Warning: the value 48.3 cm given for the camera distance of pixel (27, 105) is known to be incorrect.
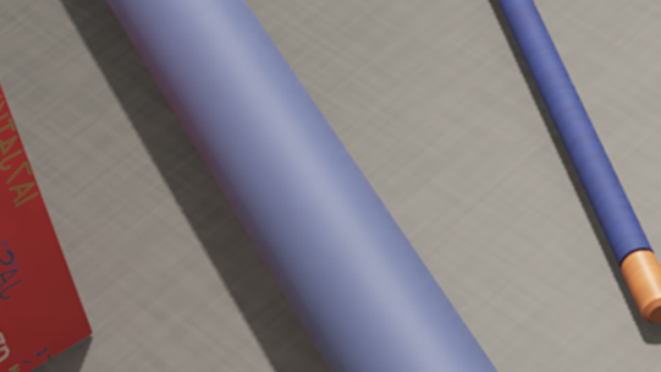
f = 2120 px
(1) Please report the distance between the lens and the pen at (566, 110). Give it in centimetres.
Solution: 42.1 cm.
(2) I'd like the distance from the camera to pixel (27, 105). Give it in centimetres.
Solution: 45.7 cm.
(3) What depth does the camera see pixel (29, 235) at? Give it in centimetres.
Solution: 38.5 cm.
